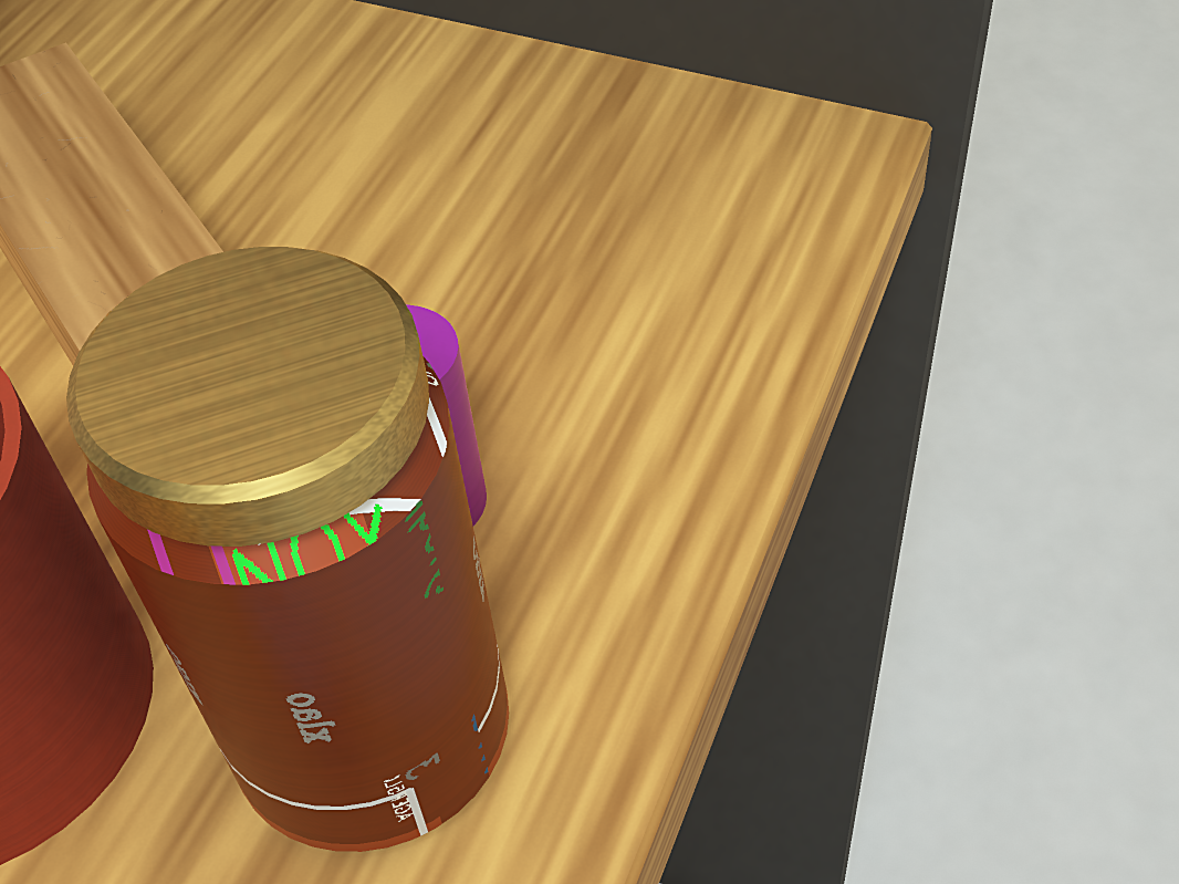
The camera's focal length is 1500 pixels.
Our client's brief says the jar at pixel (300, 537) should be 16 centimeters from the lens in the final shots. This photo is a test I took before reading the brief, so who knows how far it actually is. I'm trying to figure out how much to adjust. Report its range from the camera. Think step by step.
True size ≈ 5.7 cm
Edges: (150, 614), (462, 481)
Size in the image = √((462 − 150)² + (614 − 481)²) = 339 px
Distance from the camera = focal length × true size / size in the image = 1500 × 5.7 / 339 = 25.2 cm
